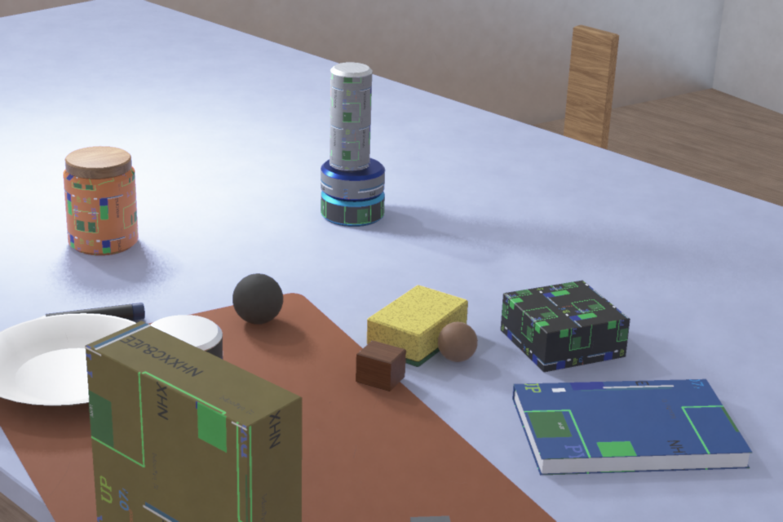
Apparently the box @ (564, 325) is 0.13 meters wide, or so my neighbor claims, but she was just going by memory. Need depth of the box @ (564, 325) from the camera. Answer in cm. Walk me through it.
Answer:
Physical span ≈ 13.4 cm
Edge pixels: (506, 335), (626, 315)
Apparent span = √((626 − 506)² + (335 − 315)²) = 122 px
Focal length ≈ 1360 px
Distance = focal length × physical span / apparent span = 1360 × 13.4 / 122 = 149.4 cm
